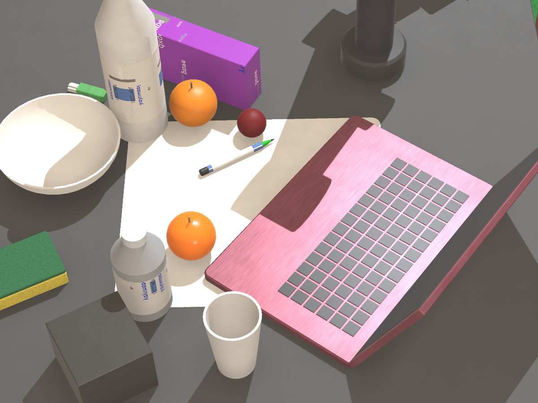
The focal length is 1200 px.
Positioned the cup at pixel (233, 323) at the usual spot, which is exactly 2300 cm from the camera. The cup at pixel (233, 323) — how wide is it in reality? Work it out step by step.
2300 cm can't be right, so I'll go by the picture.
Depth ≈ 133.3 cm
Edges: (209, 342), (260, 326)
Span in pixels = sqrt((260 - 209)^2 + (342 - 326)^2) = 53 px
True span = depth * span in pixels / focal length = 133.3 * 53 / 1200 = 5.9 cm
